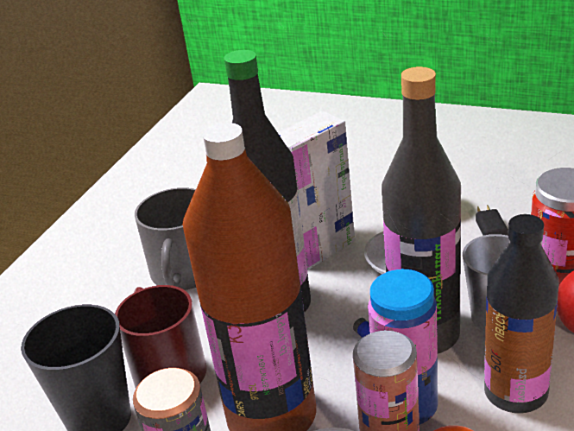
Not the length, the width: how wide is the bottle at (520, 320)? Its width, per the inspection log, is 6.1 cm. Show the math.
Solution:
Real size = 6.1 cm (your figure)
Answer: 6.1 cm
